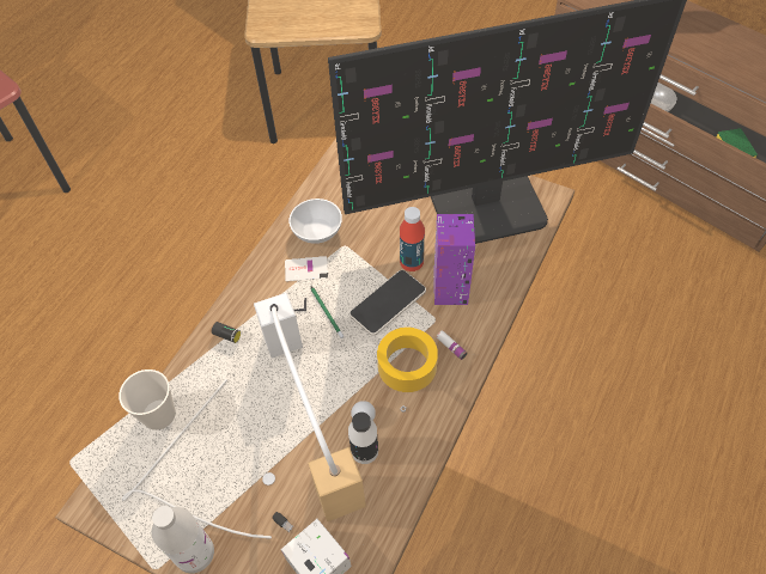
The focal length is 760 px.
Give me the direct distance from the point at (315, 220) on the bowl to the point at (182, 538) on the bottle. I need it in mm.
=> I'd say 733mm.
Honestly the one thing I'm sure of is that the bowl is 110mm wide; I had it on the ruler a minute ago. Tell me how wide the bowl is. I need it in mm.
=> 110mm
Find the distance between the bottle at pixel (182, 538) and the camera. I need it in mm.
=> Depth: 1124mm.
